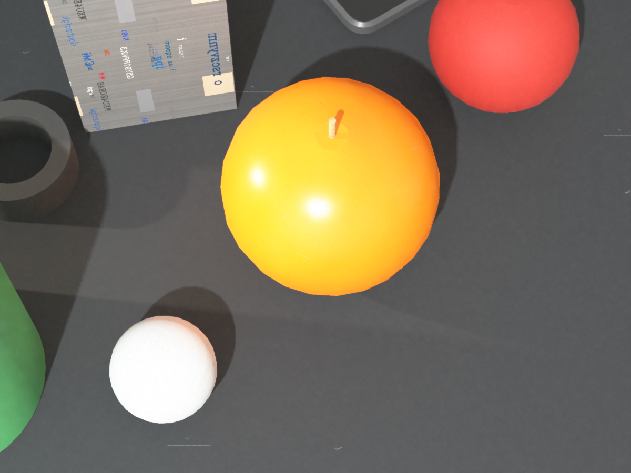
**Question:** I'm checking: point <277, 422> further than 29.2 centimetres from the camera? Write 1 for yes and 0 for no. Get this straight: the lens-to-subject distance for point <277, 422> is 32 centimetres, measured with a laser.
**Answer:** 1.

